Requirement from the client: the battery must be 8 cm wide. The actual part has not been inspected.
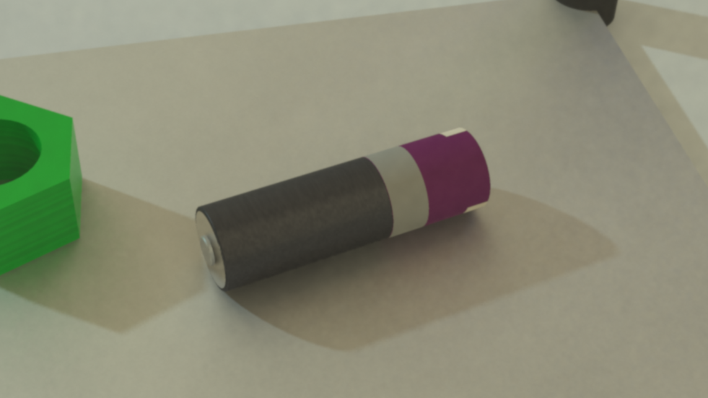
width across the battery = 2 cm.
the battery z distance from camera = 30 cm.
